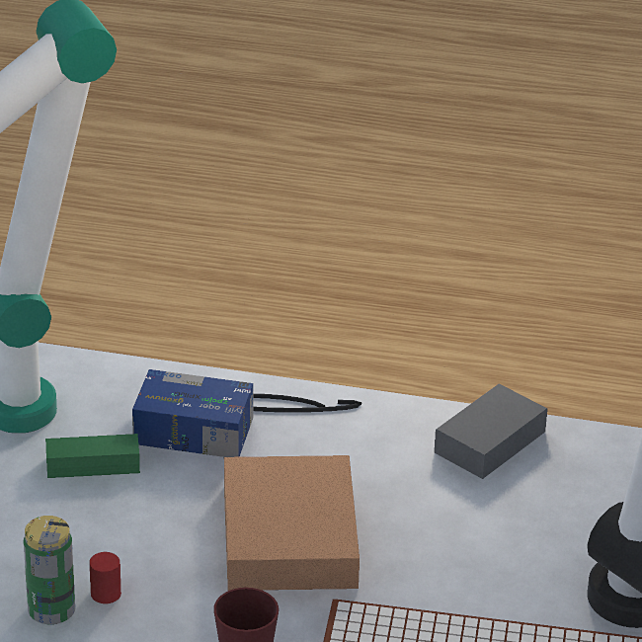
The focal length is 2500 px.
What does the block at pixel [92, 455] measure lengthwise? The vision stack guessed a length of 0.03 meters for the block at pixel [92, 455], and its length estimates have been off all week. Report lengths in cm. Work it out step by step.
Depth ≈ 359.0 cm
Opposite edges: (46, 458), (139, 453)
Size in pixels = √((139 − 46)² + (458 − 453)²) = 93 px
True size = depth × size in pixels / focal length = 359.0 × 93 / 2500 = 13.4 cm
